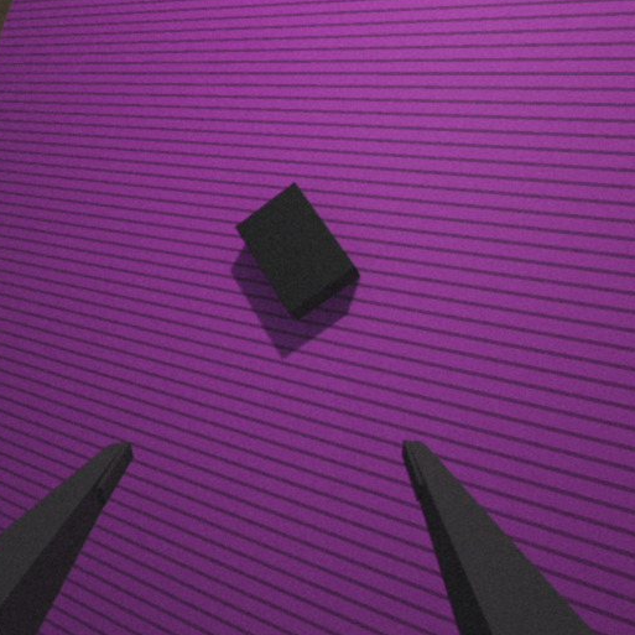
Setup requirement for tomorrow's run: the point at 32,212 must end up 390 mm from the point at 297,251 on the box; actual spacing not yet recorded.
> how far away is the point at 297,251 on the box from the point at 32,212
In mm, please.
339 mm
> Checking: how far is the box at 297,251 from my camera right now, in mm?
317 mm
